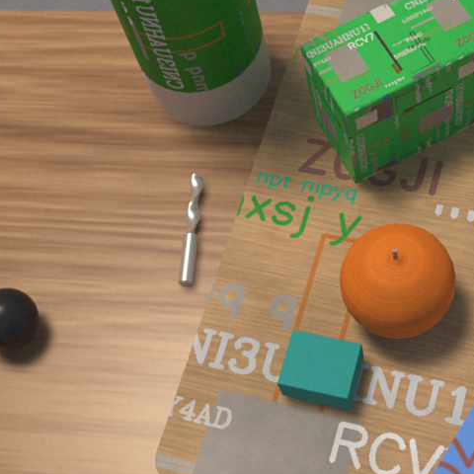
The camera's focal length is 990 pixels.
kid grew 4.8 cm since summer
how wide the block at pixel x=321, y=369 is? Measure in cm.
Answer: I'd say 4.5 cm.
